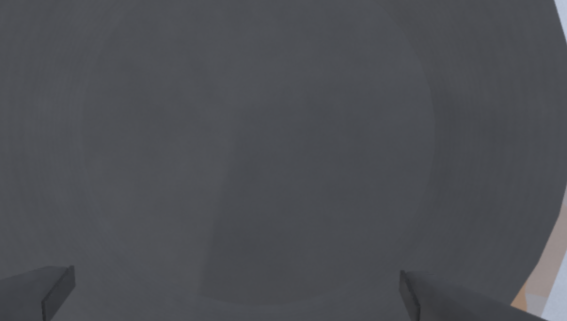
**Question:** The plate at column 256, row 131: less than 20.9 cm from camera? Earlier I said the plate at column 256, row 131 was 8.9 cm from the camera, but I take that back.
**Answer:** no

